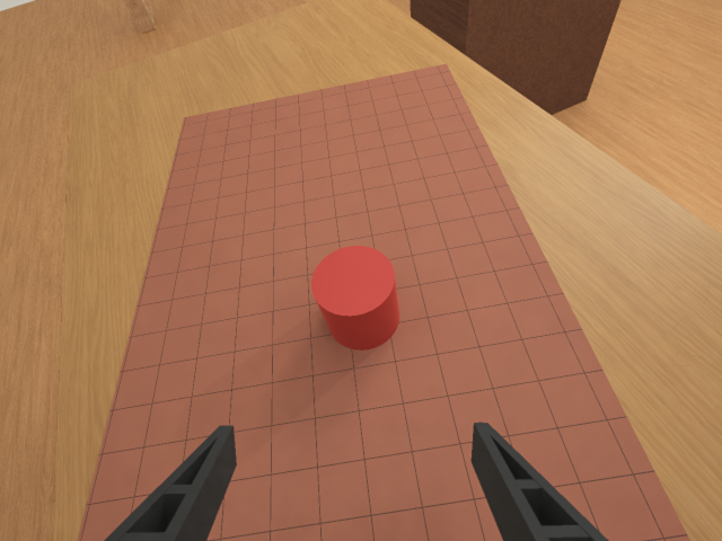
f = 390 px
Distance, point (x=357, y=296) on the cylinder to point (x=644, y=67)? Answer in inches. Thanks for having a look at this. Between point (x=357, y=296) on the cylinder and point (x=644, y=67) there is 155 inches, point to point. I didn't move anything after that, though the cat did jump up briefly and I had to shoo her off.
155 inches
